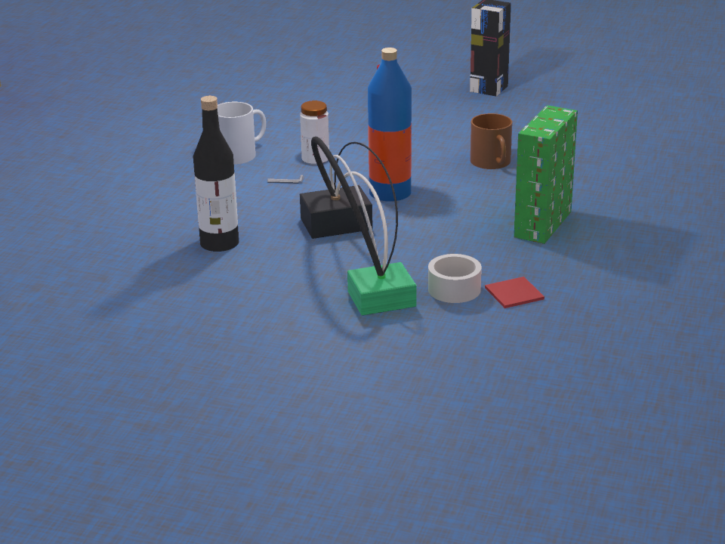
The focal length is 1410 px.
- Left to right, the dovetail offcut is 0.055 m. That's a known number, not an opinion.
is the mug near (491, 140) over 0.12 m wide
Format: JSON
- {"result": false}
